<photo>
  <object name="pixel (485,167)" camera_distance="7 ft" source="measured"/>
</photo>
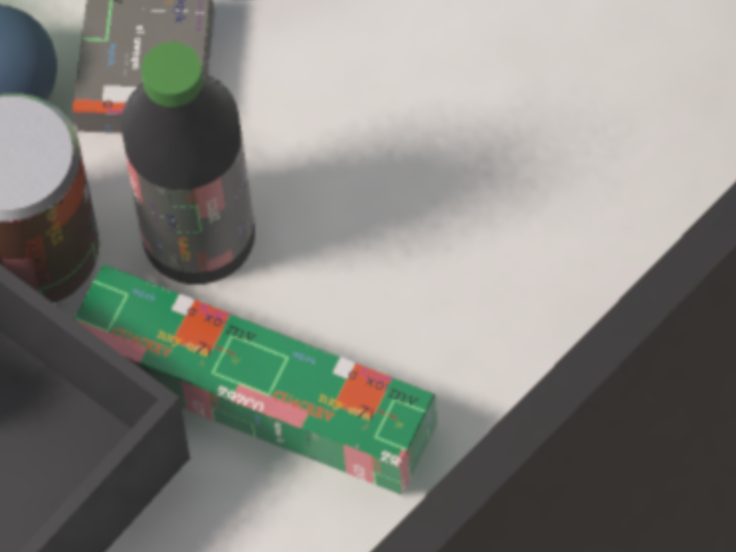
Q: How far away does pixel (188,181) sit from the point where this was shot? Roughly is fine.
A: 7 ft
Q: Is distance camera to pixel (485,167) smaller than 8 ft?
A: yes
